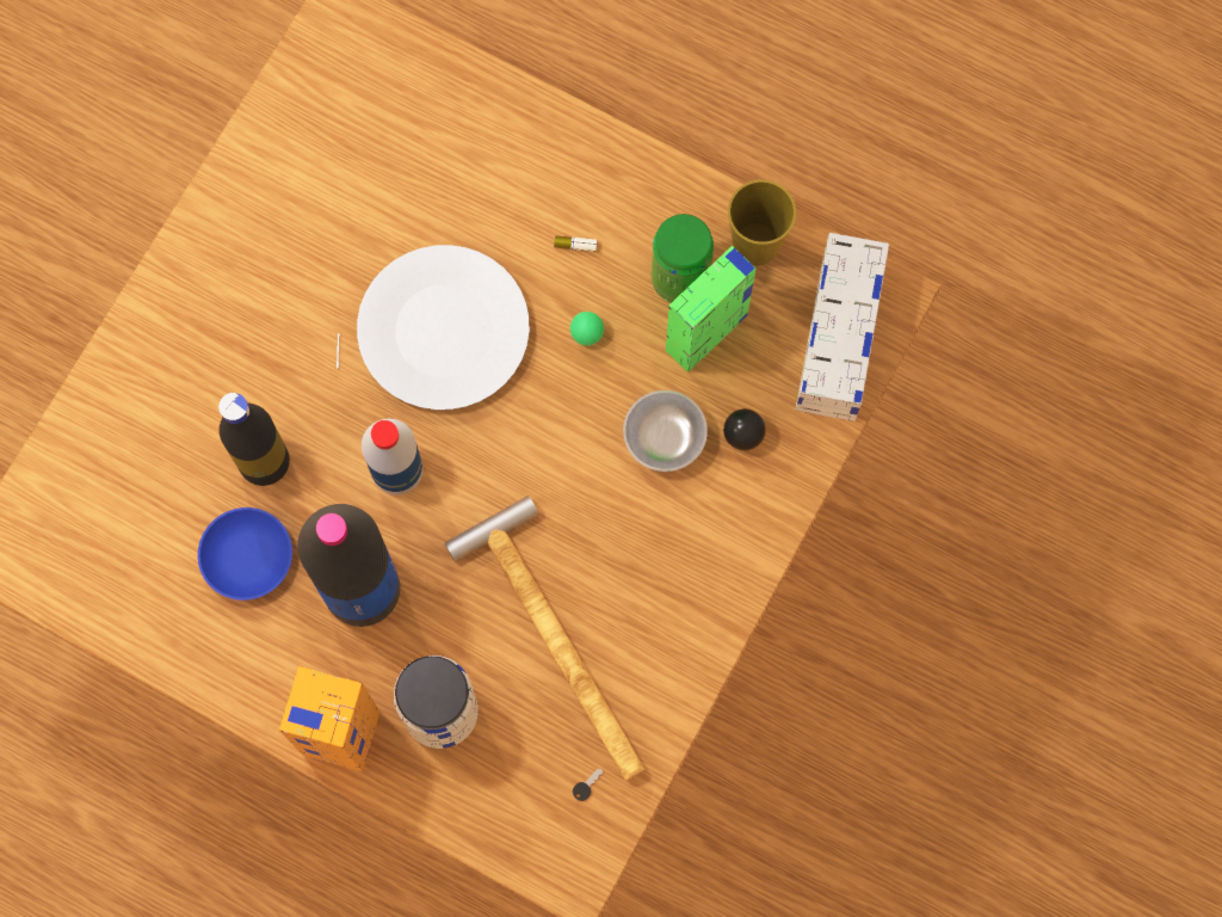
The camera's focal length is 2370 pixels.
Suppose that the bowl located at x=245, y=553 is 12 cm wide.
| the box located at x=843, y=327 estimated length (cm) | 24 |
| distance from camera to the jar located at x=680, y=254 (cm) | 302 |
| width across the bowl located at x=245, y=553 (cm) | 12 |
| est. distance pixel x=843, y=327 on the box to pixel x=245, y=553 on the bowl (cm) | 82 |
